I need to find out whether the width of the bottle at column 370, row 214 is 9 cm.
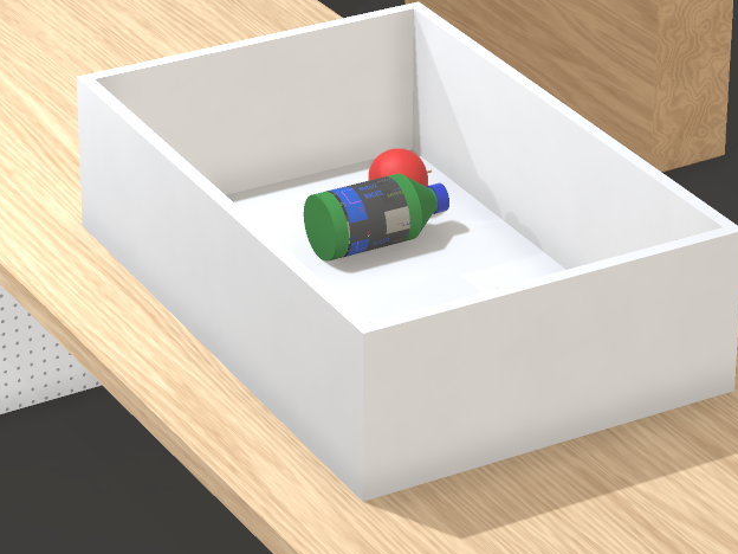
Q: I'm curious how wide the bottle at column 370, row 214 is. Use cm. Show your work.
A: Distance ≈ 316.4 cm
Opposite edges: (369, 180), (385, 246)
Span in pixels = √((385 − 369)² + (246 − 180)²) = 68 px
Focal length ≈ 3130 px
Actual span = distance × span in pixels / focal length = 316.4 × 68 / 3130 = 6.9 cm
